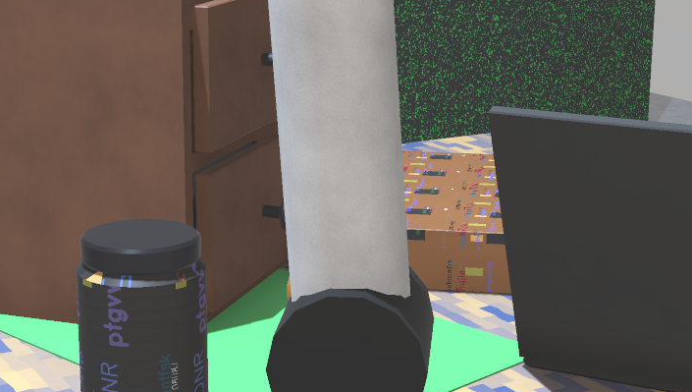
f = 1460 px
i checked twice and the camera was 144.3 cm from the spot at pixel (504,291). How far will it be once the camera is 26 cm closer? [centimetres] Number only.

118.3

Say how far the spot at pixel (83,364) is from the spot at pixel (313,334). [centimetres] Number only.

22.3

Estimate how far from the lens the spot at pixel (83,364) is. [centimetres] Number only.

101.2

